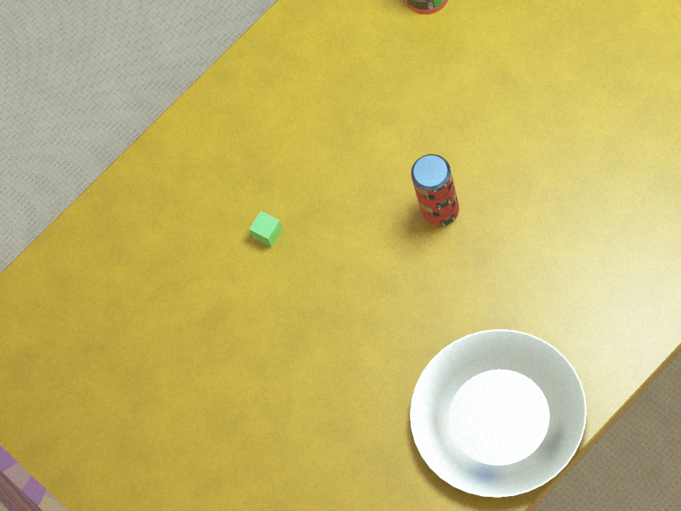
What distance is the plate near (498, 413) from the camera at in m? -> 3.3 m.
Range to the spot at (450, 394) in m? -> 3.3 m.
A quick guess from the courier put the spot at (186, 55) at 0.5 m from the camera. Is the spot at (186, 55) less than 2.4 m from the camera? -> Nope.
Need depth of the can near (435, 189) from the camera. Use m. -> 3.3 m.
